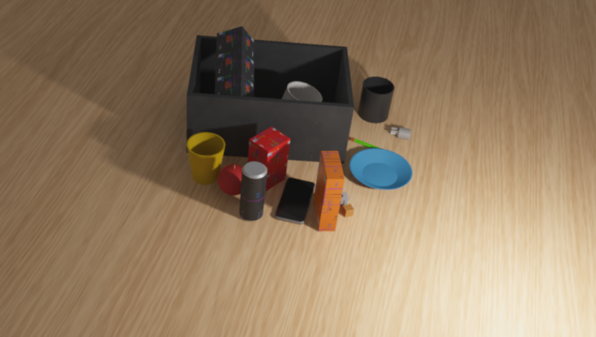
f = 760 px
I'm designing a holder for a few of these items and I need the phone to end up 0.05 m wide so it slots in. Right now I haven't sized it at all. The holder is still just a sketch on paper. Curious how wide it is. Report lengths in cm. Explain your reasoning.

Depth ≈ 171.6 cm
Endpoints: (281, 196), (309, 205)
Apparent span = √((309 - 281)² + (205 - 196)²) = 29 px
Real span = depth × apparent span / focal length = 171.6 × 29 / 760 = 6.5 cm
